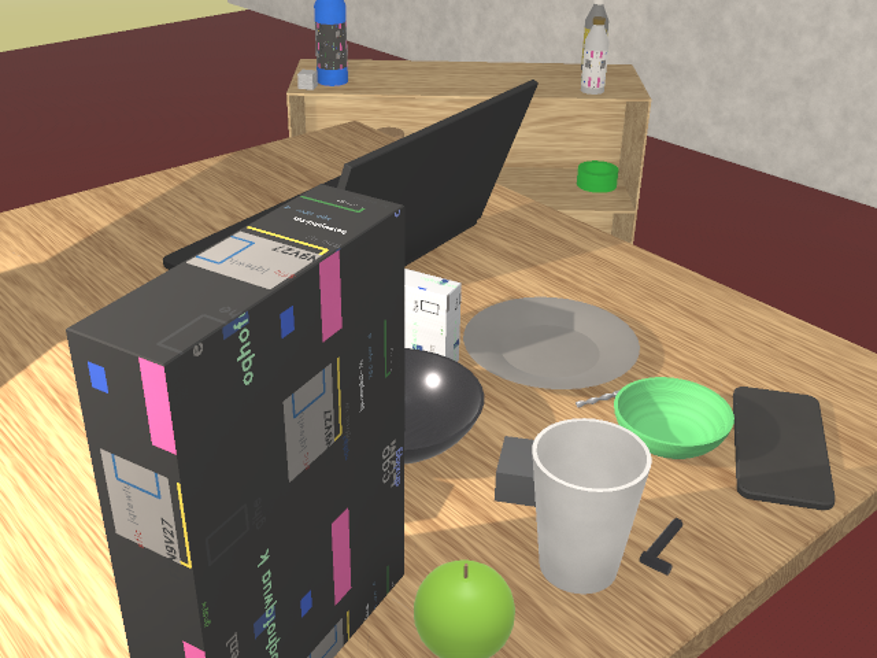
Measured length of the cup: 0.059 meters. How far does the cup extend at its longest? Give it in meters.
0.059
